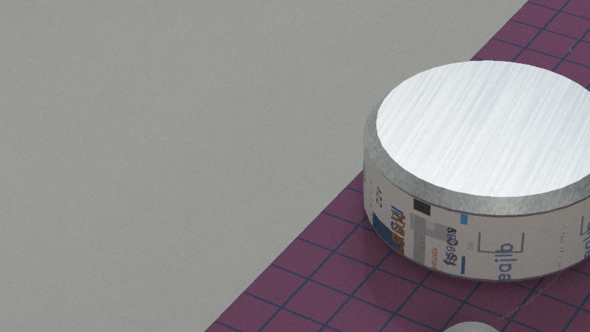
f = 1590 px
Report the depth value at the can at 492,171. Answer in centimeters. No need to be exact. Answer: 50cm
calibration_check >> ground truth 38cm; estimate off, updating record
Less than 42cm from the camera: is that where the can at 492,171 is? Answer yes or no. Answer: Yes
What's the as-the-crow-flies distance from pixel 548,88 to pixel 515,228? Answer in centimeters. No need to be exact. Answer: 5cm
